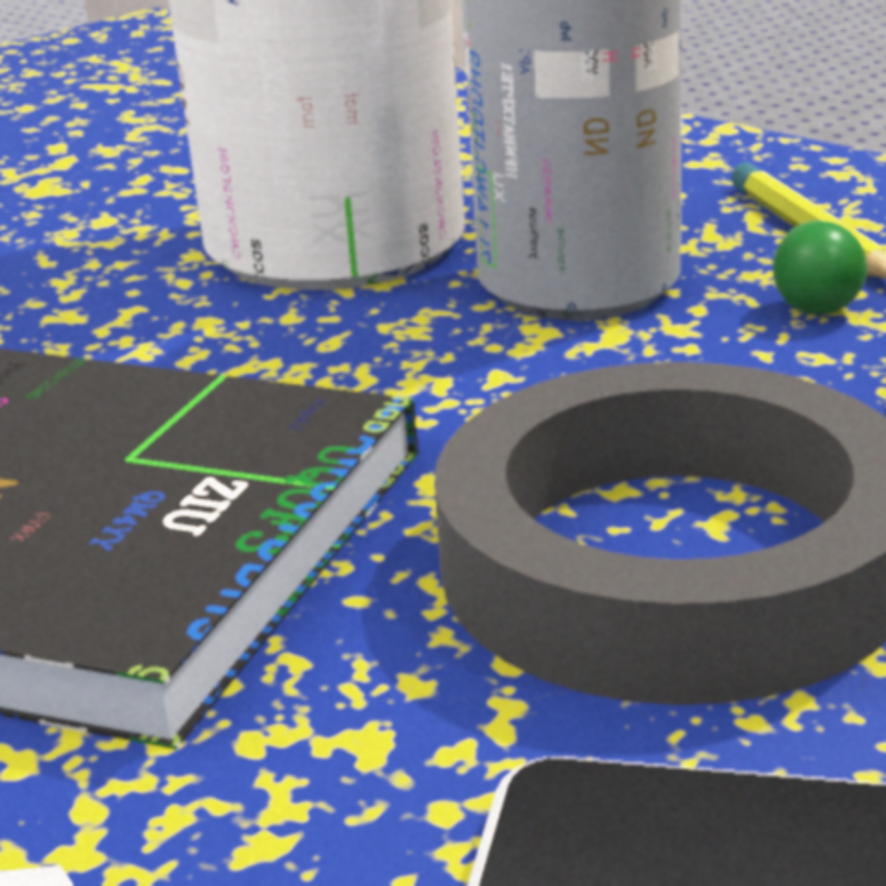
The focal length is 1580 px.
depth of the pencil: 53.1 centimeters.
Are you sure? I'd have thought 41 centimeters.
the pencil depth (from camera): 53.1 centimeters.
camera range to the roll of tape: 29.9 centimeters.
